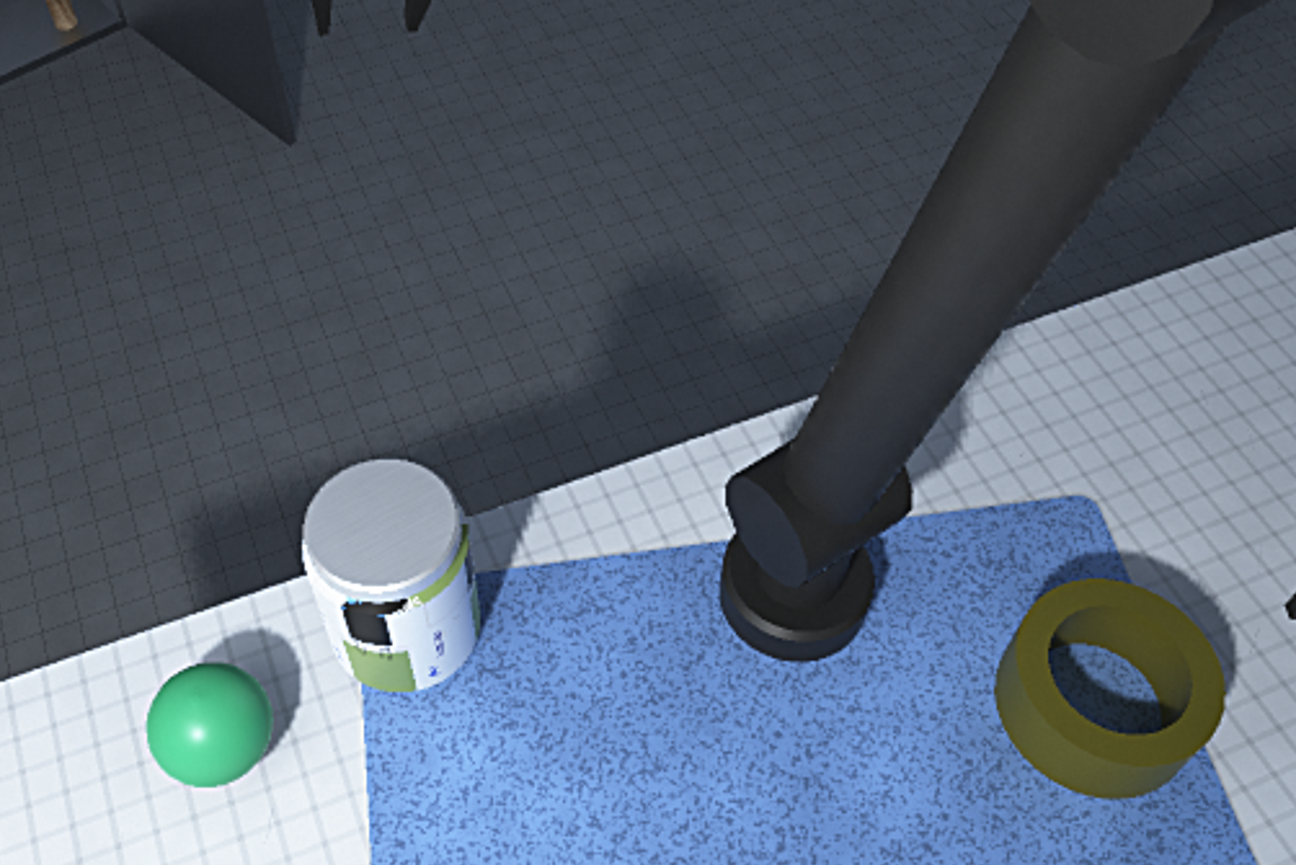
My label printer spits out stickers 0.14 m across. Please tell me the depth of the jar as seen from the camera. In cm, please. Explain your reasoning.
Real size ≈ 8.3 cm
Edge pixels: (318, 600), (470, 549)
Size in the image = √((470 - 318)² + (600 - 549)²) = 160 px
Focal length ≈ 1330 px
Depth = focal length · real size / size in the image = 1330 · 8.3 / 160 = 69.0 cm
